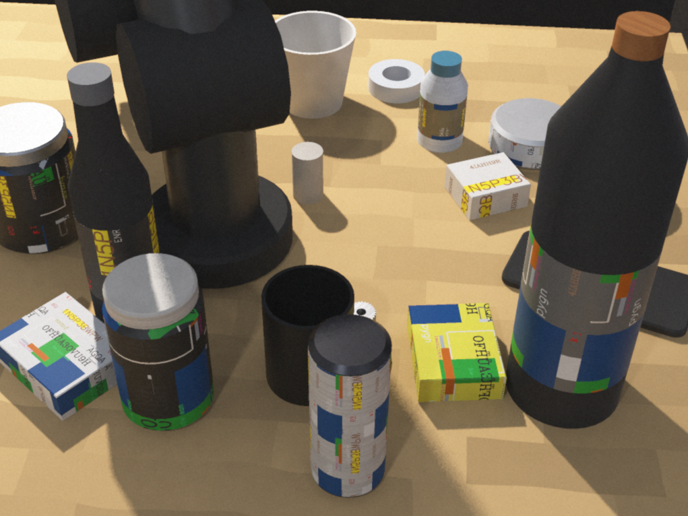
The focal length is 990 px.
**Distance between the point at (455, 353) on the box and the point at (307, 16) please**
45.7 cm

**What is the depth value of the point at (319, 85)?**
102 cm

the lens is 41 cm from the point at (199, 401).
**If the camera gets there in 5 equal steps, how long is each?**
8.2 cm

